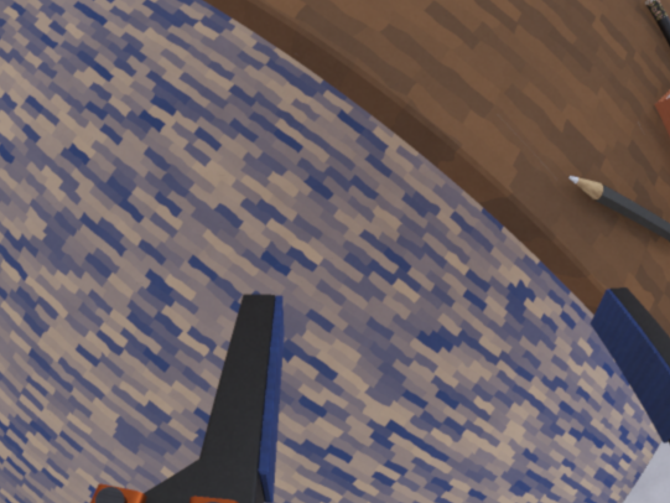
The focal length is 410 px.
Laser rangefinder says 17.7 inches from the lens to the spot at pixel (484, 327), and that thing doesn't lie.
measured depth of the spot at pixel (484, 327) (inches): 17.7
